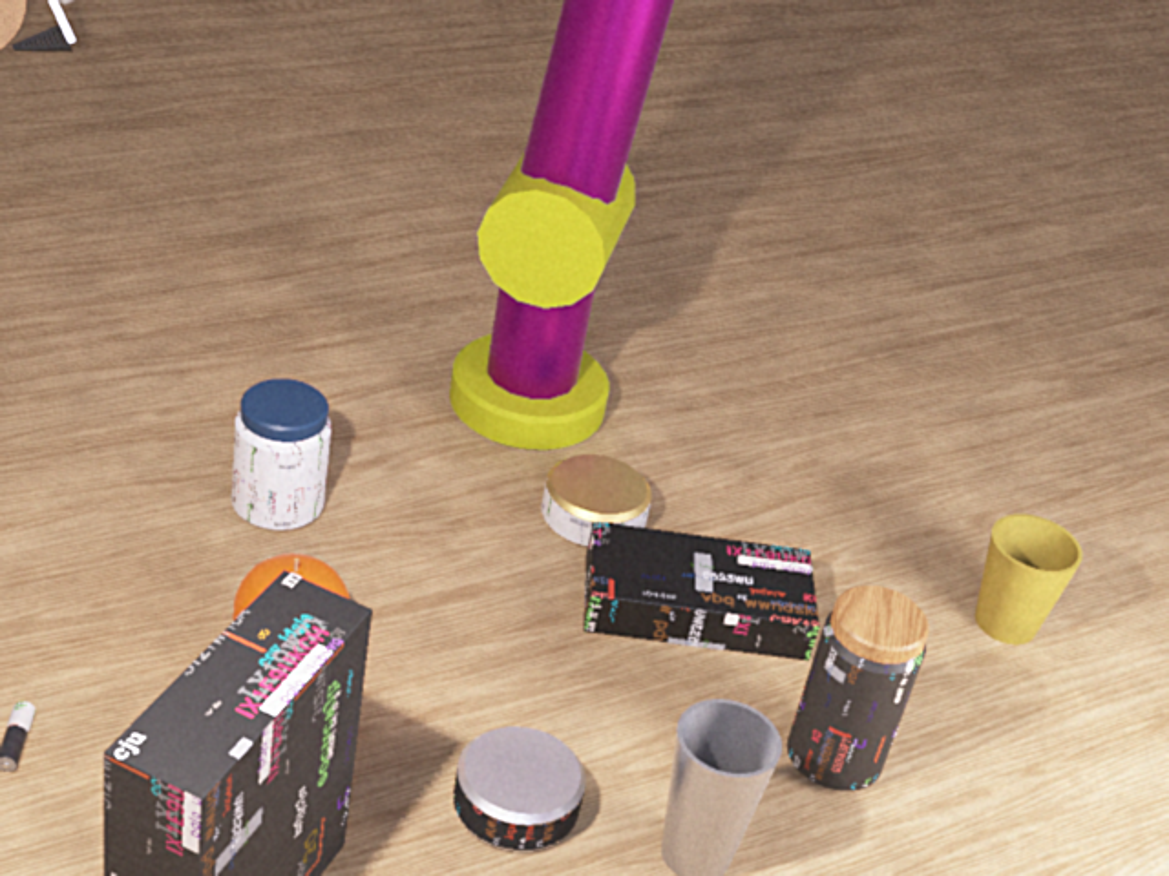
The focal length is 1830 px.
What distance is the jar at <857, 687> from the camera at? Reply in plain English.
1.21 meters, roughly.

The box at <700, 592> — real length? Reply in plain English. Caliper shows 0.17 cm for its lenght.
That 0.17 cm doesn't fit this picture. I'd estimate 0.17 meters.

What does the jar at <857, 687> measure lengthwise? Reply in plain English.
I'd say 0.15 meters.

